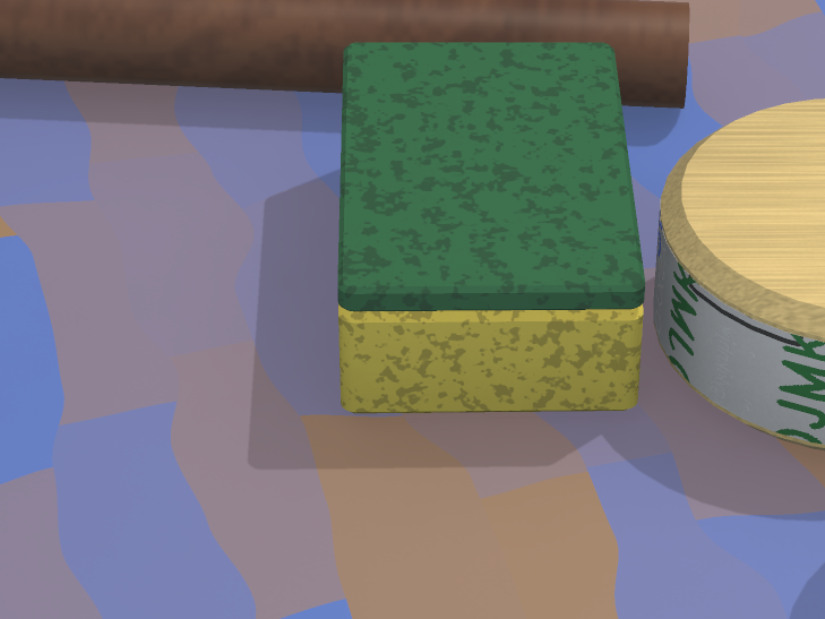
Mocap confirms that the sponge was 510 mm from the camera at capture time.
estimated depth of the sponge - 510 mm
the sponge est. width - 59 mm
